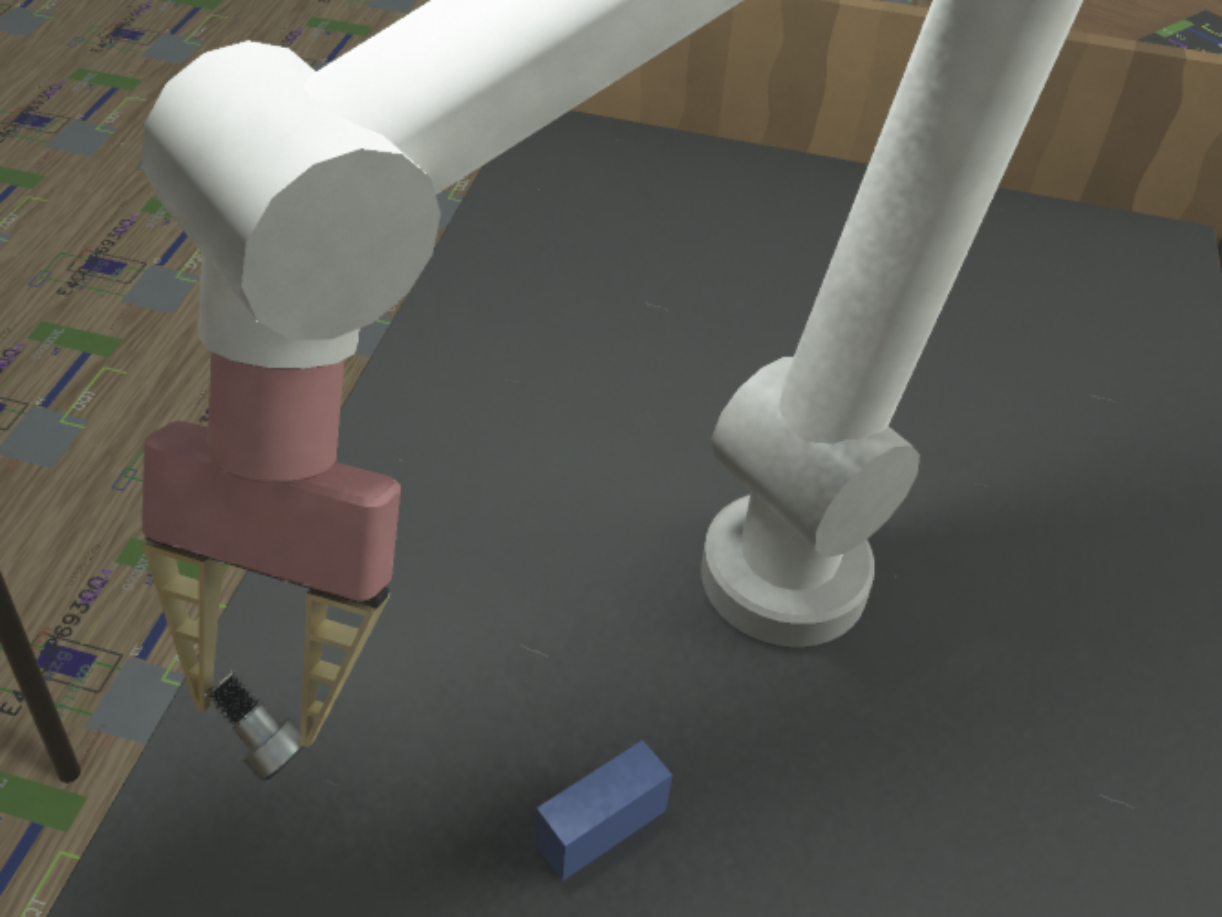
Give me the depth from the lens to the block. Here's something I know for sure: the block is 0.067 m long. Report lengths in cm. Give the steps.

Real size = 6.7 cm (given)
Edges: (540, 850), (665, 767)
Size in the image = sqrt((665 - 540)^2 + (850 - 767)^2) = 150 px
Focal length: about 1310 px
Depth = focal length * real size / size in the image = 1310 * 6.7 / 150 = 58.5 cm
